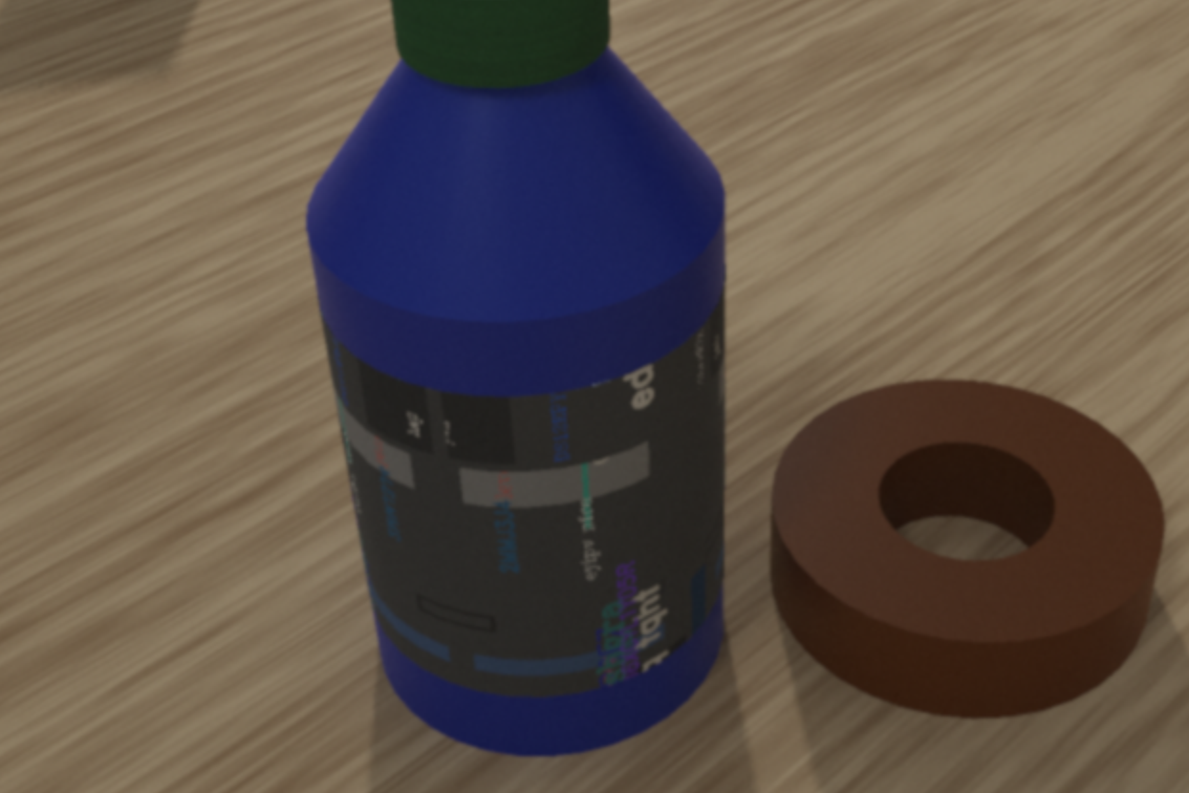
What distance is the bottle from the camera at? I'd say 23.5 cm.
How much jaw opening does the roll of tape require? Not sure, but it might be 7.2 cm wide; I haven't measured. 6.7 cm, roughly.
